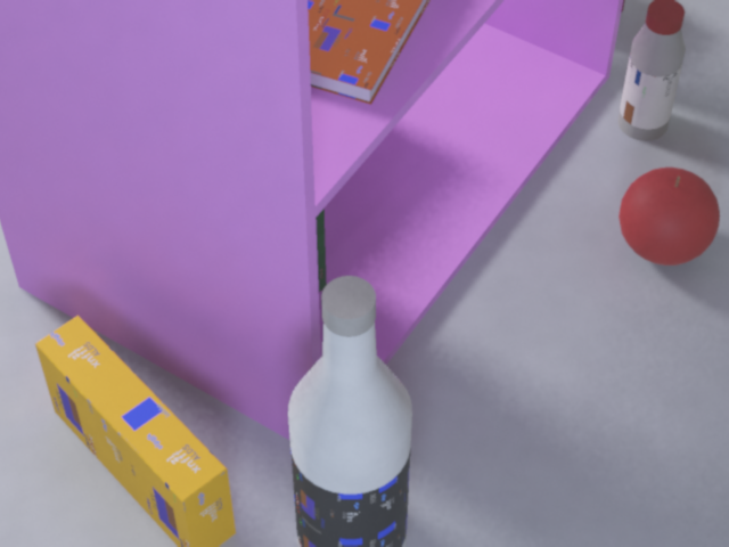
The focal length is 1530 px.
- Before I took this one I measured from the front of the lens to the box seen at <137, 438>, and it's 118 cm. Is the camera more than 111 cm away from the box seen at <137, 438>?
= Yes.
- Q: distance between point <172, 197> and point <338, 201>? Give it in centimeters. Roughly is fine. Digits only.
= 34
